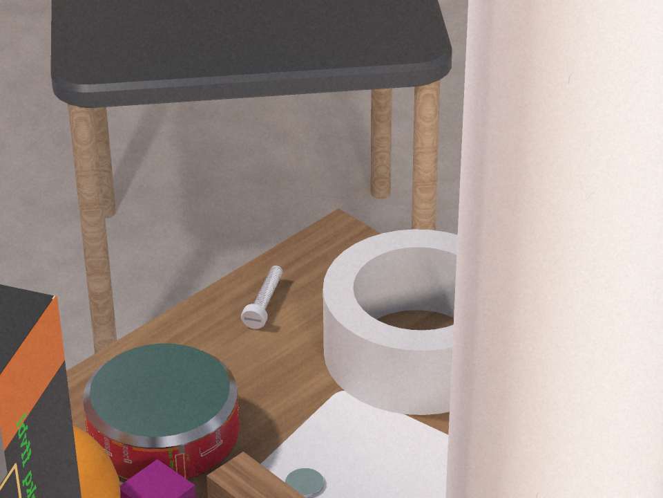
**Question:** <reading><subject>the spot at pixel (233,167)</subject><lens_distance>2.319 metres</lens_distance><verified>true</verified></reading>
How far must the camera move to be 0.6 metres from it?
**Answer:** 1.719 metres

